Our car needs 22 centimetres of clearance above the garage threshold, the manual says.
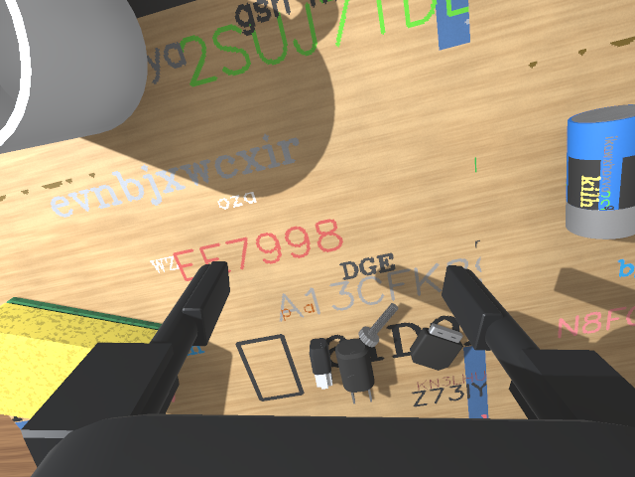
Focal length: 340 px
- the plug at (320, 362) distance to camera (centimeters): 23.7
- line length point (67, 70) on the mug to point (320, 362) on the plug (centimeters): 20.8
